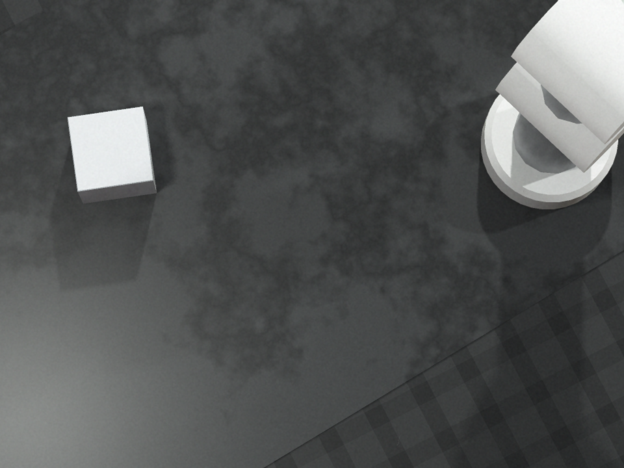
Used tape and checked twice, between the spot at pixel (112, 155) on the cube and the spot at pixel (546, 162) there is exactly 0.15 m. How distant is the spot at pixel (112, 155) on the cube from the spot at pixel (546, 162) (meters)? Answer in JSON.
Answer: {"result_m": 0.15}
